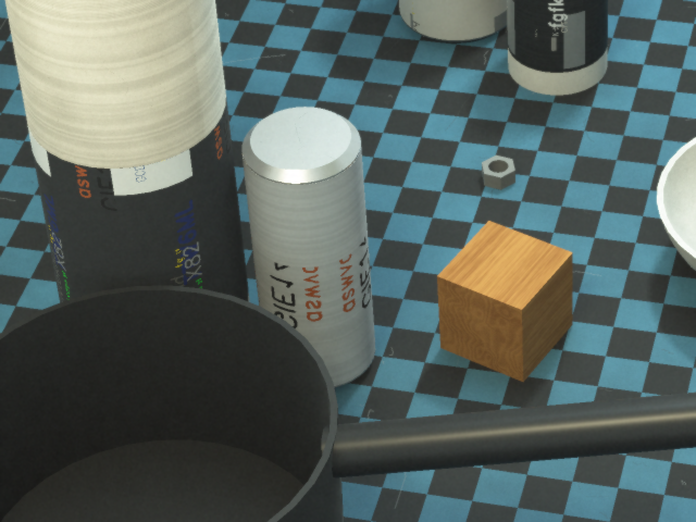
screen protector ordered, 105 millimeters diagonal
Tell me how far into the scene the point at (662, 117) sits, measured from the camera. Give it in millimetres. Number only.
1325
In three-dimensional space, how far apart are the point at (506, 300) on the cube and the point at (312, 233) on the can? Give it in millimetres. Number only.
102
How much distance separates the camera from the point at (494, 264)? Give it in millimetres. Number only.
1176
